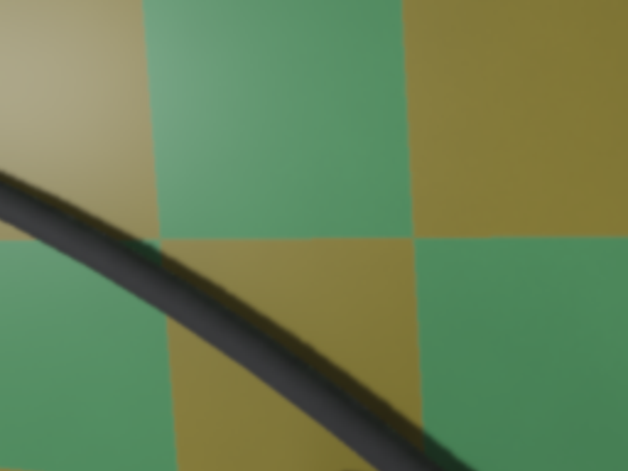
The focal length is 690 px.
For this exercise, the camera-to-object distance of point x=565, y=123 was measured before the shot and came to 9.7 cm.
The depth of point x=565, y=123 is 9.7 cm.
